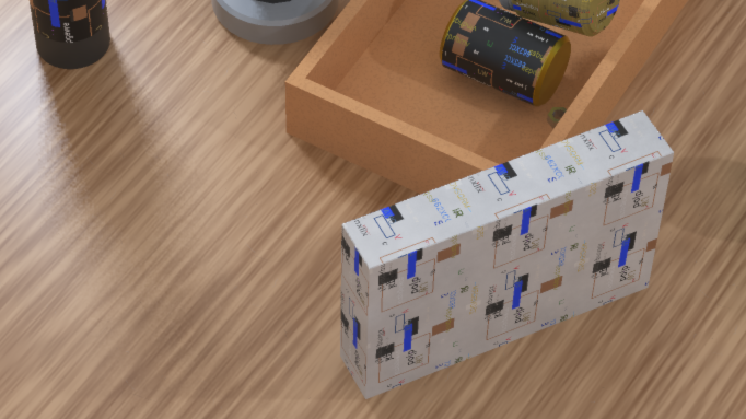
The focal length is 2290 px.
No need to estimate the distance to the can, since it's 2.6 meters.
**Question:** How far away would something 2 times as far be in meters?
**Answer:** 5.2 meters

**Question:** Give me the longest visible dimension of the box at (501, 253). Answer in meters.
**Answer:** 0.36 meters

